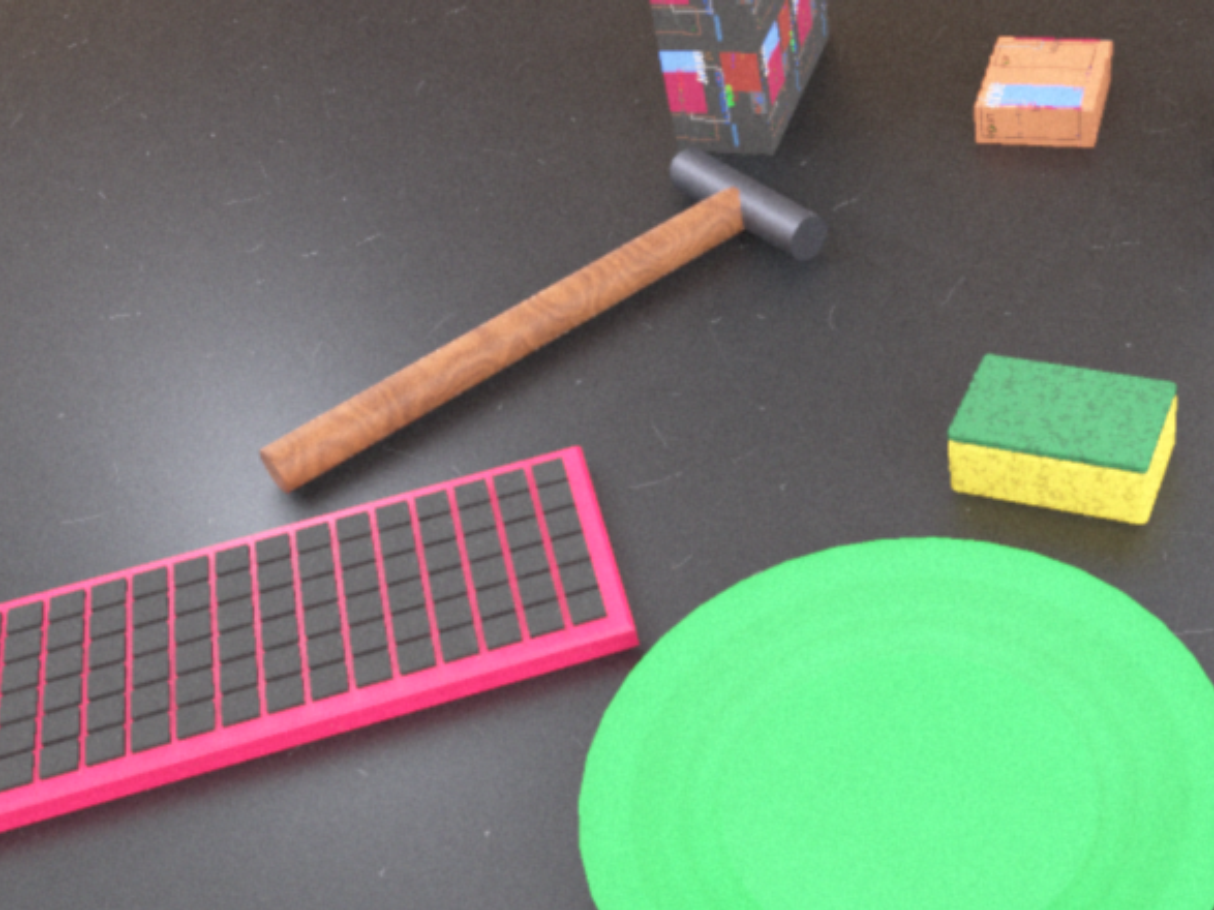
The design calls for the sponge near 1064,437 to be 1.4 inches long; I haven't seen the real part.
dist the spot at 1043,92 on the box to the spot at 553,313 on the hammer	12.7 inches
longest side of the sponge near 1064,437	3.8 inches
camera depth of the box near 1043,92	39.3 inches
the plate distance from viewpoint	26.4 inches
